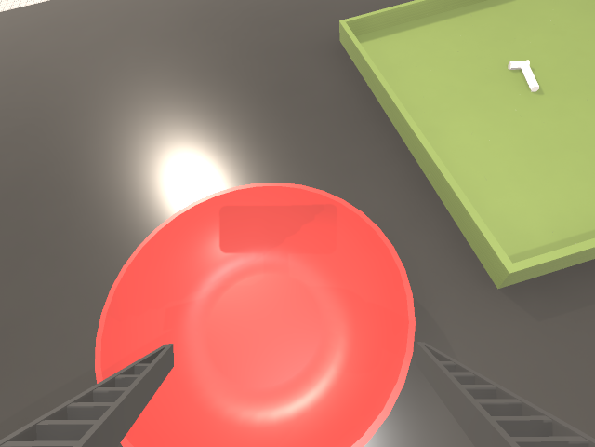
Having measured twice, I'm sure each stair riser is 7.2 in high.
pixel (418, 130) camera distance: 10.7 in
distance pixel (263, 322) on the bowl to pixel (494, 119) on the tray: 9.1 in
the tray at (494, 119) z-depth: 11.5 in
